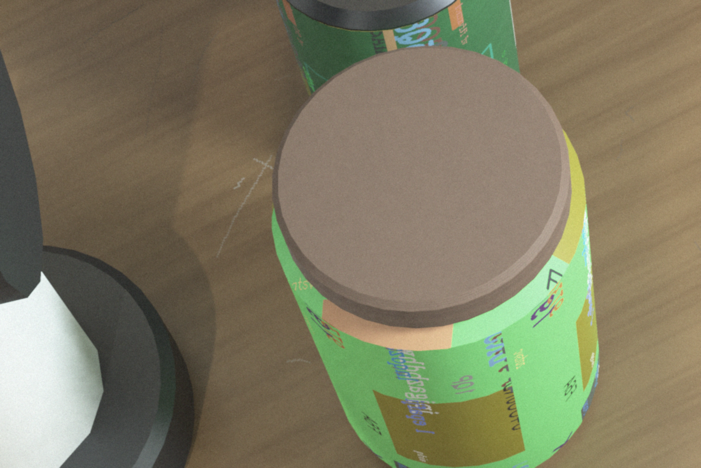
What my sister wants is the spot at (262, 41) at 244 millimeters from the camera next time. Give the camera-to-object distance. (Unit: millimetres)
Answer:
693 millimeters
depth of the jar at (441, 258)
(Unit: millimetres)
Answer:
487 millimeters
